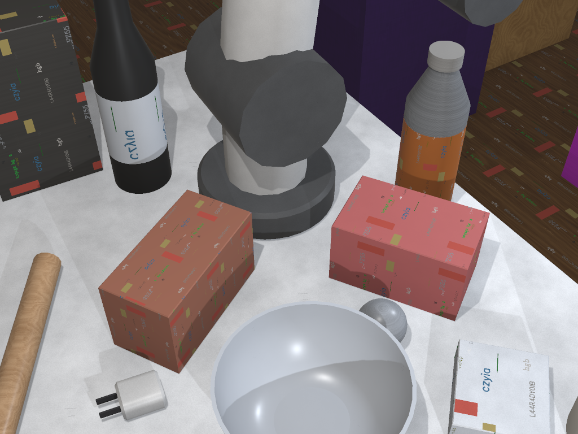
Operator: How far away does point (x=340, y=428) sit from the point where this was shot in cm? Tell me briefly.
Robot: It's about 55.5 cm away.
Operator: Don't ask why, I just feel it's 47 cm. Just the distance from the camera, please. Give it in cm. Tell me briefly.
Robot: Roughly 55.5 cm.
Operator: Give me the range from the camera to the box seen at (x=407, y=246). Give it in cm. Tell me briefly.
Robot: Close to 60.4 cm.
